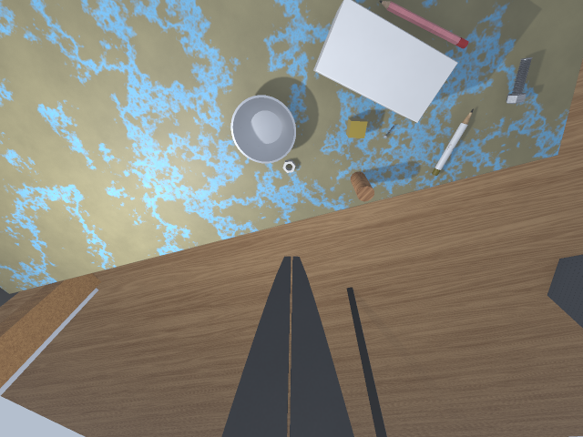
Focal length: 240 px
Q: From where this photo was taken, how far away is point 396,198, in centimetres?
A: About 125.3 cm.
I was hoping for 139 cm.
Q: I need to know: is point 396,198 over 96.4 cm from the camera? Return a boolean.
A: True
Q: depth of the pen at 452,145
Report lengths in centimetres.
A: 37.6 cm.
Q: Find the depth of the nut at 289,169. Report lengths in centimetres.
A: I'd estimate 41.2 cm.
